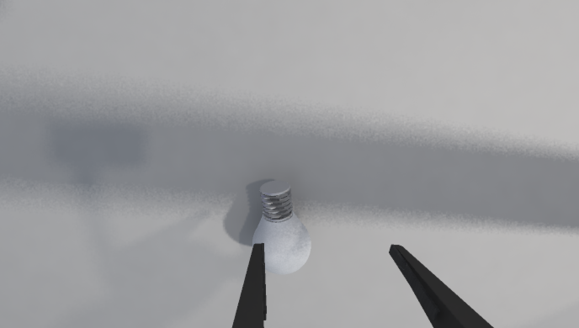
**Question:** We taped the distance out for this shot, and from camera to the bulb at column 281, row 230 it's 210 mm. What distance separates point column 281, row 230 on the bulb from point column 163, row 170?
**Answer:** 117 mm

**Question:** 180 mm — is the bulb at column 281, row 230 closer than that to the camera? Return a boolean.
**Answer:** false

